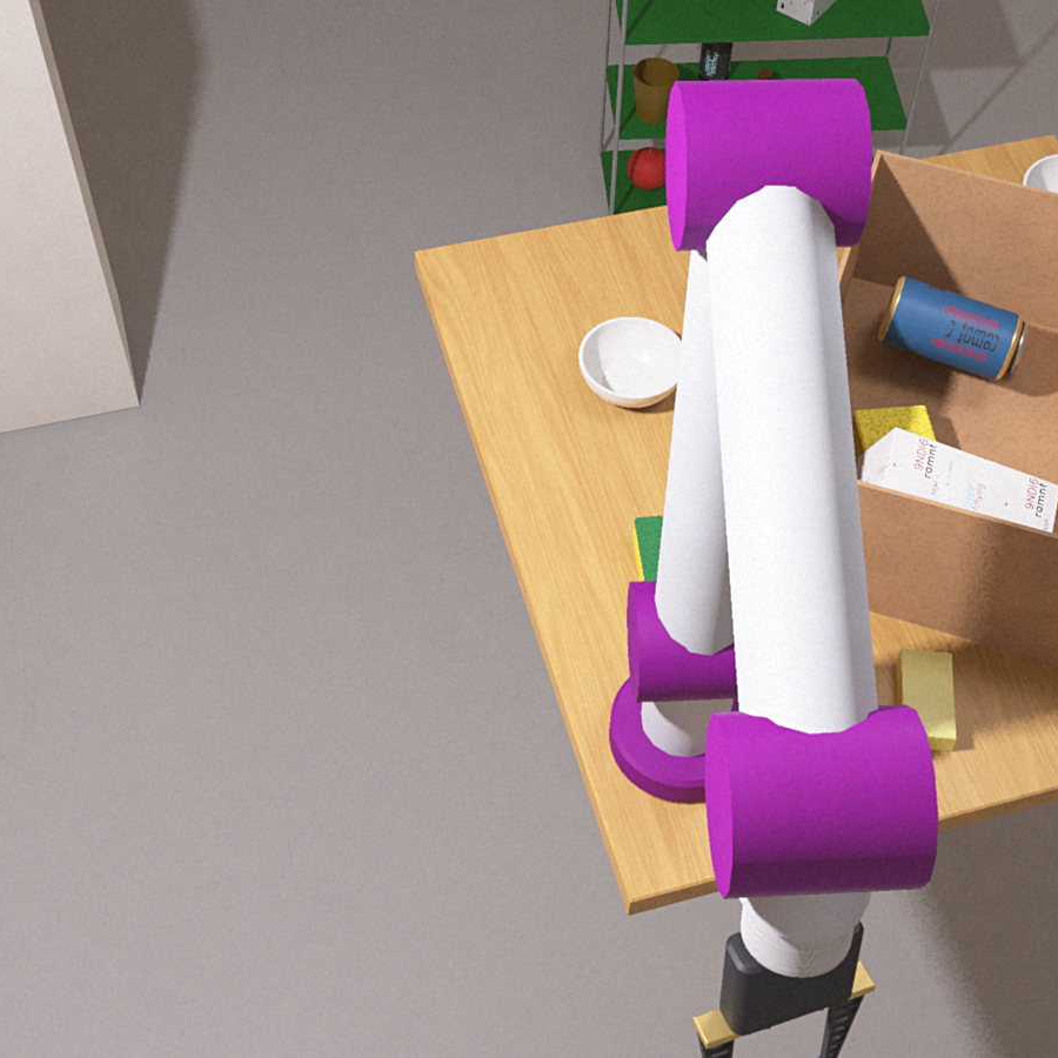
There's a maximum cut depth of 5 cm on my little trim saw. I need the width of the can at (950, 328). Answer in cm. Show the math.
Depth: about 159.9 cm
Edge pixels: (939, 361), (961, 295)
Size in the image = sqrt((961 - 939)^2 + (361 - 295)^2) = 70 px
Focal length: about 1700 px
Actual size = depth * size in the image / focal length = 159.9 * 70 / 1700 = 6.6 cm
